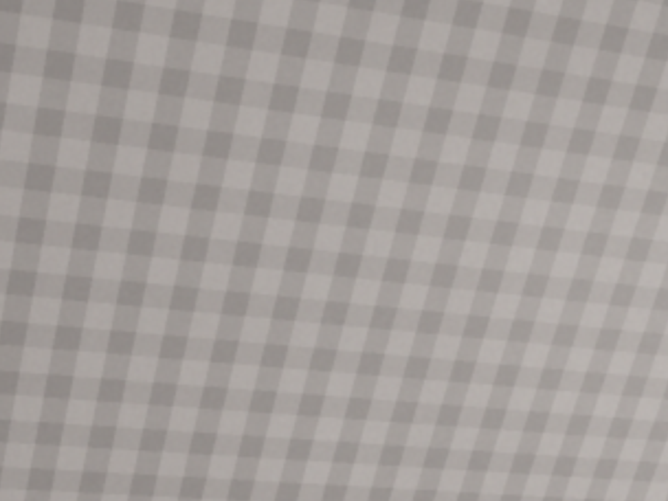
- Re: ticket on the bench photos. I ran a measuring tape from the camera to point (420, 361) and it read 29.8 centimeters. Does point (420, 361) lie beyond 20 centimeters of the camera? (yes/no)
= yes
